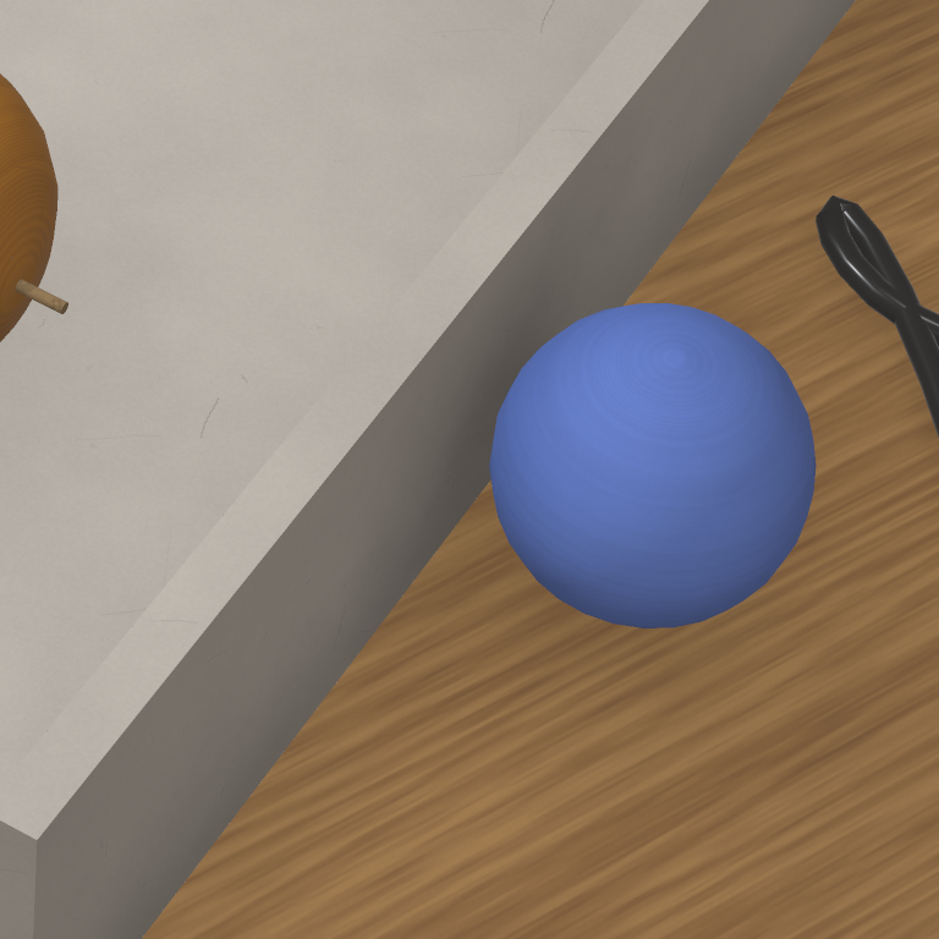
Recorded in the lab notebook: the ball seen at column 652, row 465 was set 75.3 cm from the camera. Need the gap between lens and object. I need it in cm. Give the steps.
Depth = 75.3 cm (your figure)
There's nothing to calculate: the depth is 75.3 cm.
